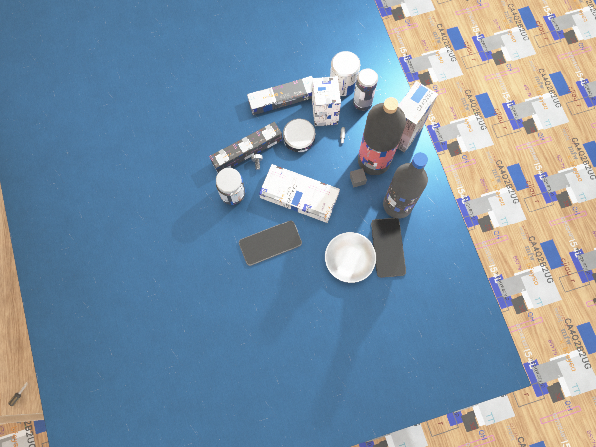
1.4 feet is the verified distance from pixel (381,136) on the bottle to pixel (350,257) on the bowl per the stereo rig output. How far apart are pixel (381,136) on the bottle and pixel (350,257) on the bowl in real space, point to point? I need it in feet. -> 1.4 feet
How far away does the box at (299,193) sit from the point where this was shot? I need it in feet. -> 6.5 feet
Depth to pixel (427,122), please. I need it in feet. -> 9.8 feet
